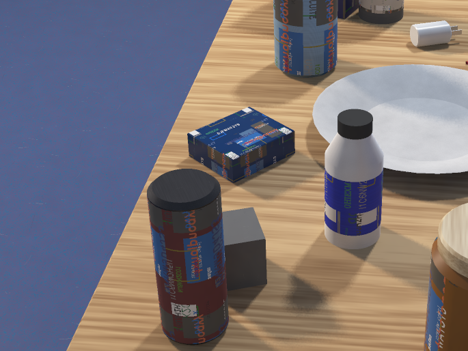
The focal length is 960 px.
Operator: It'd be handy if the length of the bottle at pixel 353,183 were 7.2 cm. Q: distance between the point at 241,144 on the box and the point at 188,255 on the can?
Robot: My estimate is 26.9 cm.
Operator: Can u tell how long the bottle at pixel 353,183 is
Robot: About 12.6 cm.
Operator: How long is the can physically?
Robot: About 13.9 cm.
